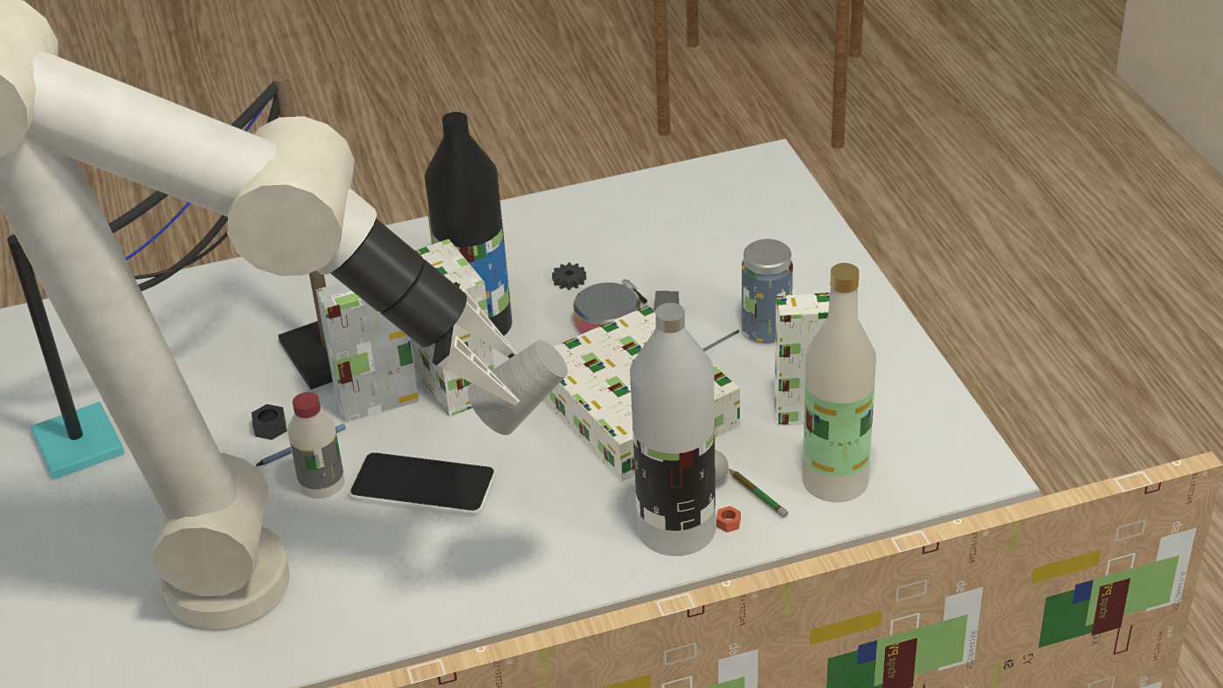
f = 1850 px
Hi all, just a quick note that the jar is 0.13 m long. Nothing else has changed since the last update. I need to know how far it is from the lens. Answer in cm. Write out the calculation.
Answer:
Real span = 13.0 cm (from the question)
Endpoints: (767, 239), (767, 342)
Span in pixels = 342 - 239 = 103 px
Depth = focal length × real span / span in pixels = 1850 × 13.0 / 103 = 233.5 cm
